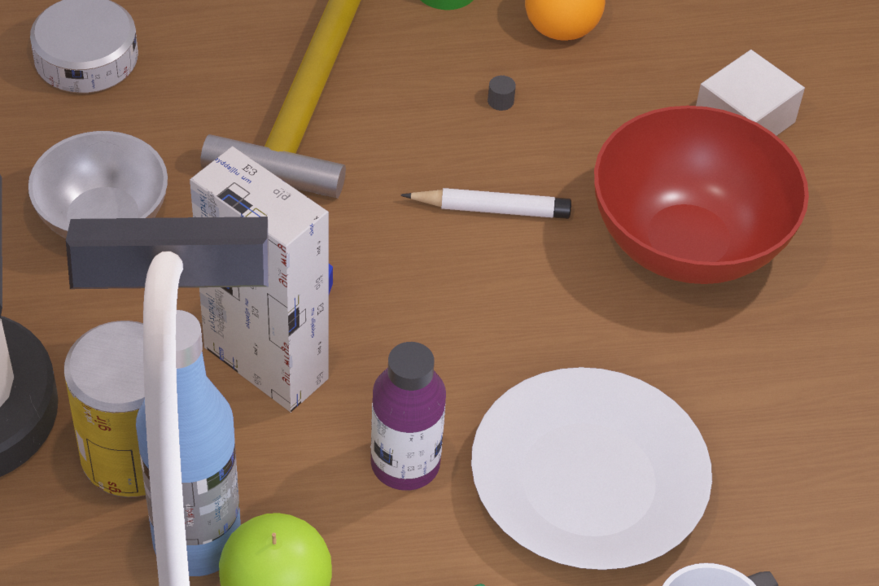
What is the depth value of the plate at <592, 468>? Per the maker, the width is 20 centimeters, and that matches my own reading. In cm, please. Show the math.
Actual size = 20.0 cm, as given
Edges: (472, 468), (710, 468)
Size in the image = 710 − 472 = 238 px
Focal length ≈ 1880 px
Distance = focal length × actual size / size in the image = 1880 × 20.0 / 238 = 158.0 cm
